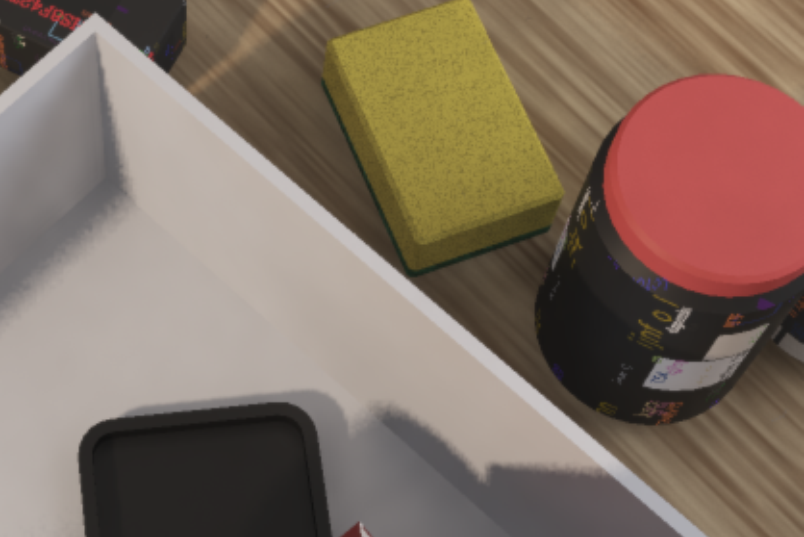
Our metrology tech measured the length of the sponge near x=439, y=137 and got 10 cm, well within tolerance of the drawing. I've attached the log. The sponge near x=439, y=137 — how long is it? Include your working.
True size = 10.0 cm (given)
No estimate is needed, so the answer is 10.0 cm.
